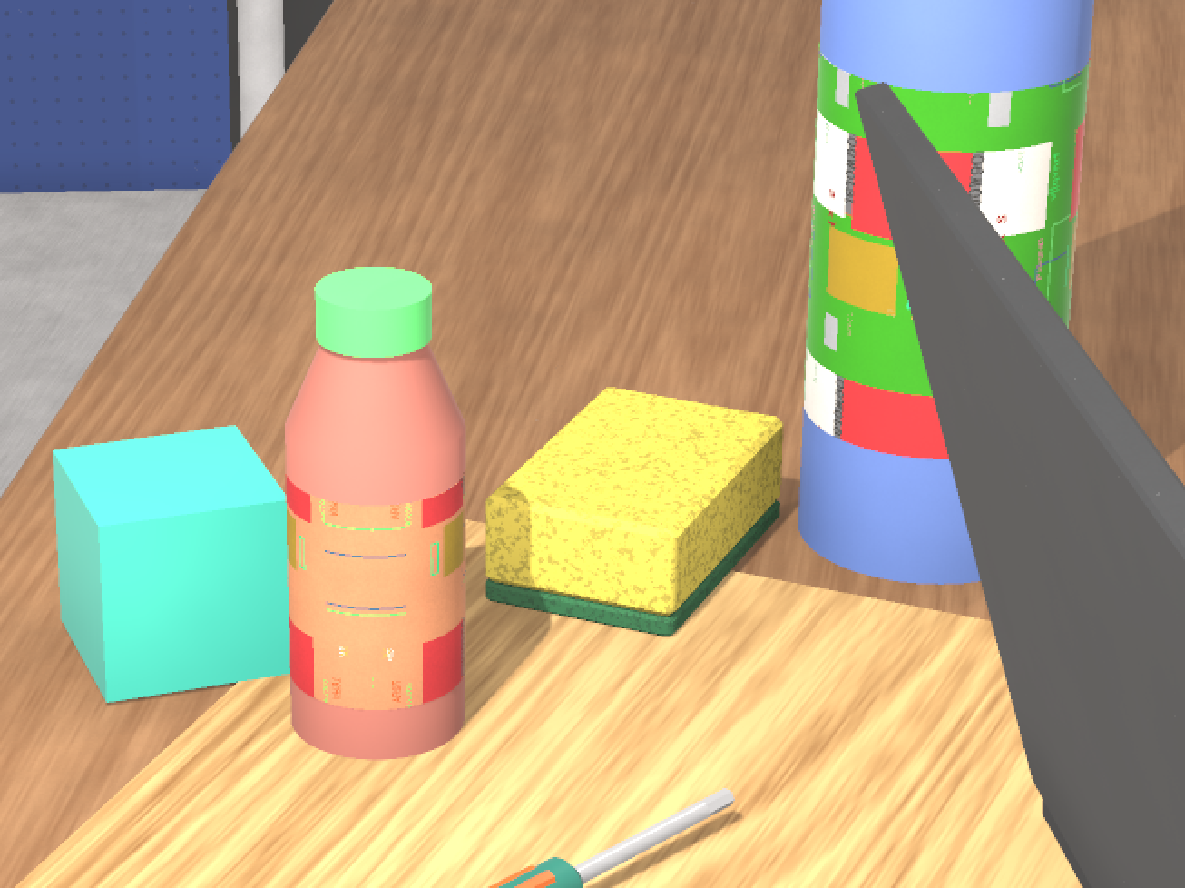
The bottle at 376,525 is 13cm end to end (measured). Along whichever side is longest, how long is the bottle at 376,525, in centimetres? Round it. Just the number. 13
